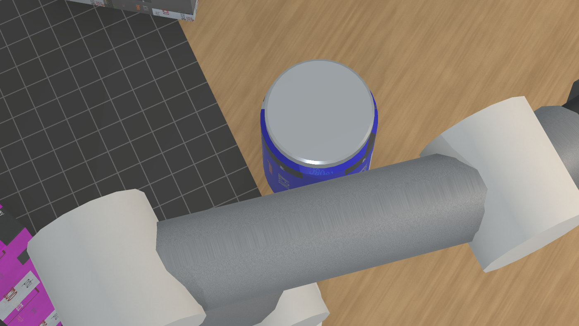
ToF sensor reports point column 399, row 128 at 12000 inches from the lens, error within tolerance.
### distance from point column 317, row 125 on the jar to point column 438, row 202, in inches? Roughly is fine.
10 inches

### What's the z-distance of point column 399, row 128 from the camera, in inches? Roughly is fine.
Roughly 53 inches. The 12000 inches figure must have the wrong number or unit.

